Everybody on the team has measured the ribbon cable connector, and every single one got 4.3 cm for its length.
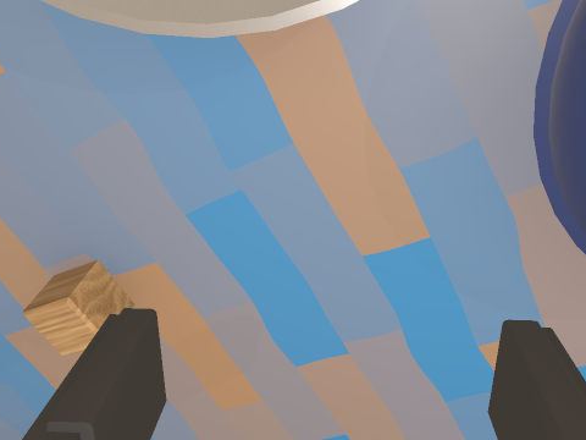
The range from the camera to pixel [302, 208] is 17.4 cm.
